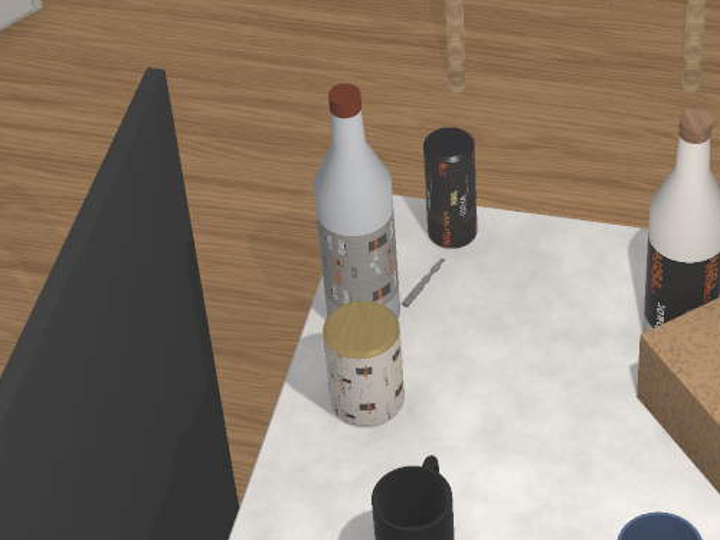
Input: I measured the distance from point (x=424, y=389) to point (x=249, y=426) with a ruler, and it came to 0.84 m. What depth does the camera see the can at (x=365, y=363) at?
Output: It's 1.87 m away.
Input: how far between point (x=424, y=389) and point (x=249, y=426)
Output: 0.84 m
